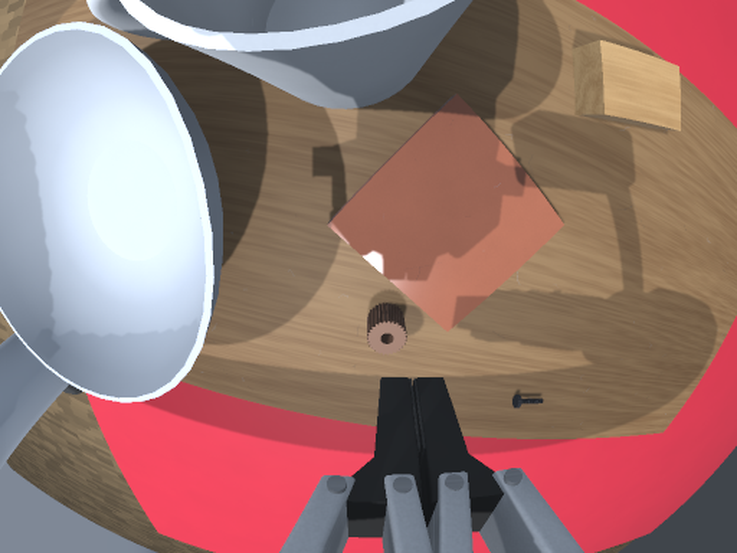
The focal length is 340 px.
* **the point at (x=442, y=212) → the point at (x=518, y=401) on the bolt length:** 5.6 inches
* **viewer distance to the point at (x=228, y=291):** 7.2 inches
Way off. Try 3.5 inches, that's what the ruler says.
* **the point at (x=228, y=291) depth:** 3.5 inches
